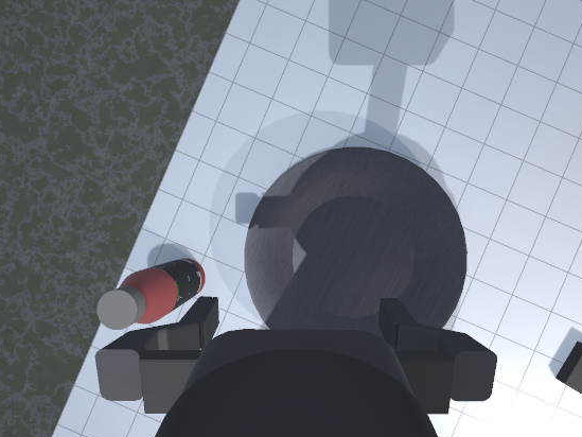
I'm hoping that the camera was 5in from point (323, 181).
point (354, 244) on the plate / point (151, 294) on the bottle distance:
9in.
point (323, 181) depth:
15in.
